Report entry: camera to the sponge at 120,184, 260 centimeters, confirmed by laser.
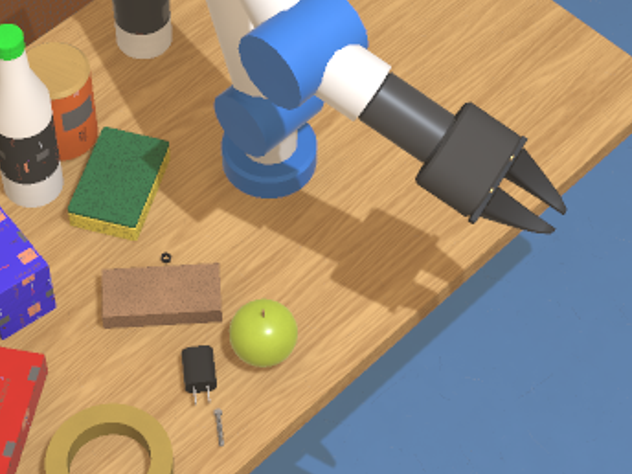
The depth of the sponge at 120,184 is 260 centimeters.
